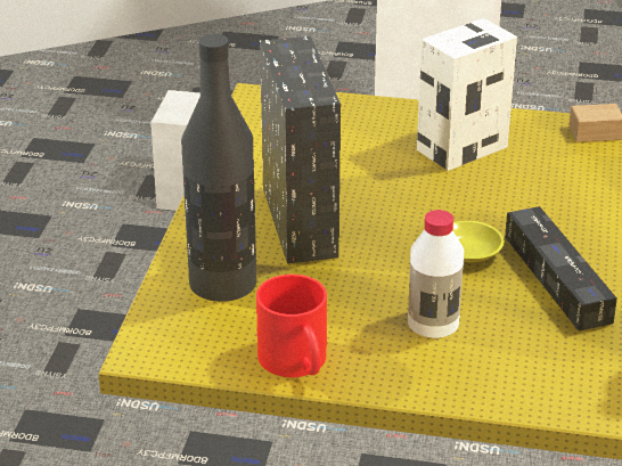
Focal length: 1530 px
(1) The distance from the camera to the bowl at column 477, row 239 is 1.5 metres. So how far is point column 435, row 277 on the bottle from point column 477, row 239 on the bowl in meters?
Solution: 0.17
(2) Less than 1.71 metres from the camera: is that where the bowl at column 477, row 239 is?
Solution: Yes.
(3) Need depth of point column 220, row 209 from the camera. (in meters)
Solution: 1.36
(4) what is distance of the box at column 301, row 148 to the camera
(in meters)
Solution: 1.4
